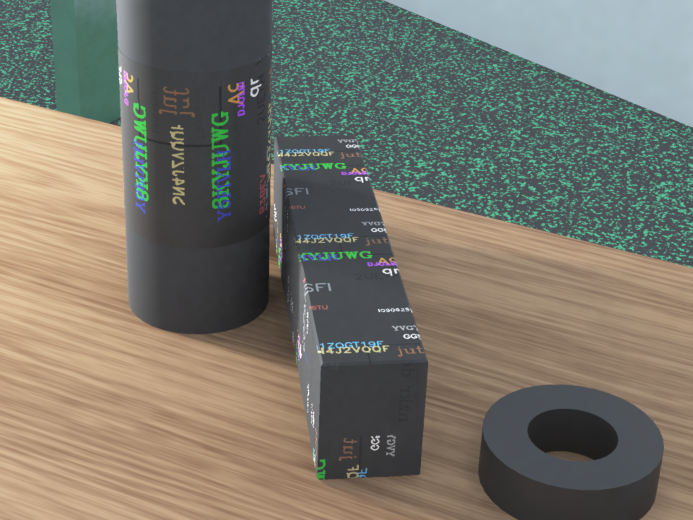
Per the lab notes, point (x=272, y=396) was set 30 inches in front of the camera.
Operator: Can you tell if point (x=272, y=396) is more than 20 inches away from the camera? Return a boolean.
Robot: true
